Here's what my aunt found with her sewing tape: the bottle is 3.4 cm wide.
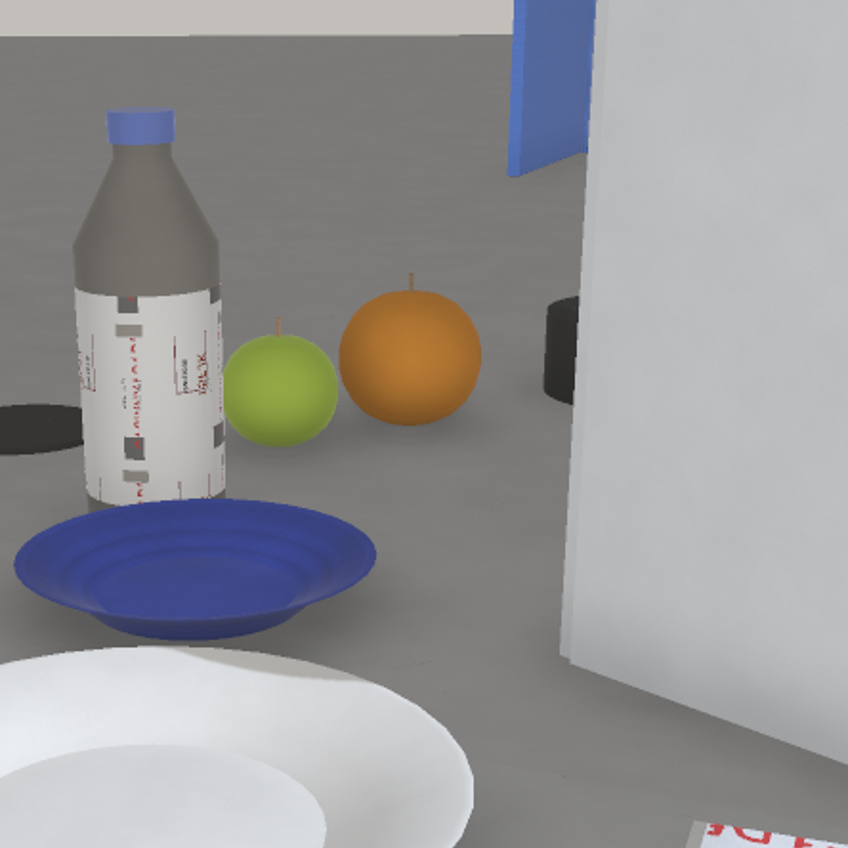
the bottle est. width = 3.4 cm
